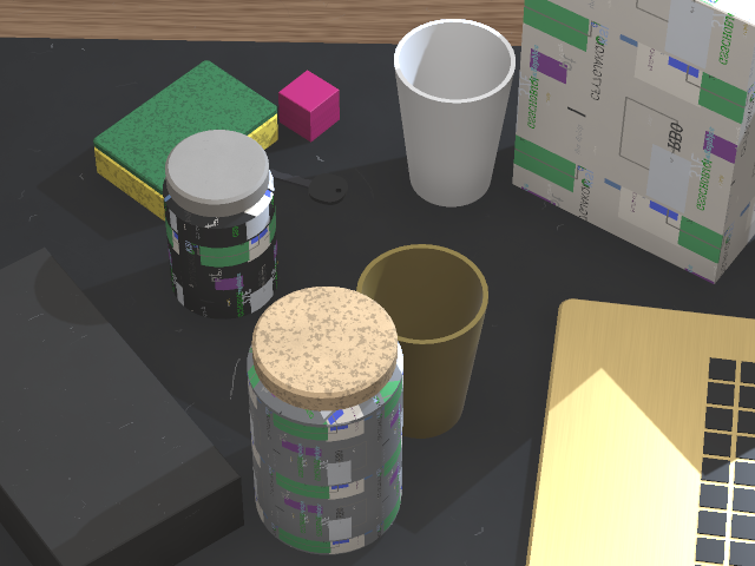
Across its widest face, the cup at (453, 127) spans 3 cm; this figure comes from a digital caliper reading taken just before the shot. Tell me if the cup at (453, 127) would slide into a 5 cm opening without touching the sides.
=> Yes
